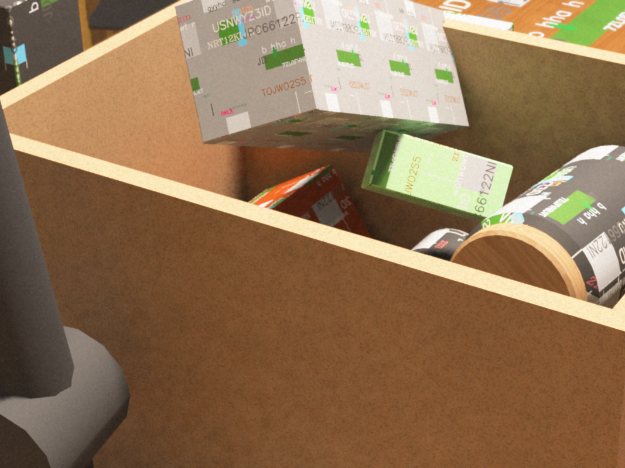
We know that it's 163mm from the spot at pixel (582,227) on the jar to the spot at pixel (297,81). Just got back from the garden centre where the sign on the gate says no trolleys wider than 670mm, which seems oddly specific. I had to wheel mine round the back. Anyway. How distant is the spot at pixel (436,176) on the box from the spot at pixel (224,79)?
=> 141mm
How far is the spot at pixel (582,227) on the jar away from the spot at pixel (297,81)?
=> 163mm
